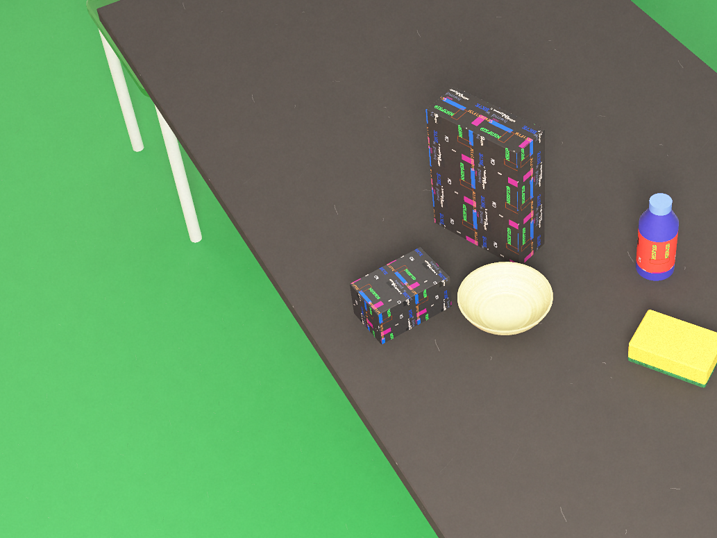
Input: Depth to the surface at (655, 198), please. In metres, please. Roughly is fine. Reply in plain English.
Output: Looks like 1.8 meters.
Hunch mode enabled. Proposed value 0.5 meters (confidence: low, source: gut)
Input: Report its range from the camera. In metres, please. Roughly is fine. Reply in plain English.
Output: Estimated at 1.8 meters.
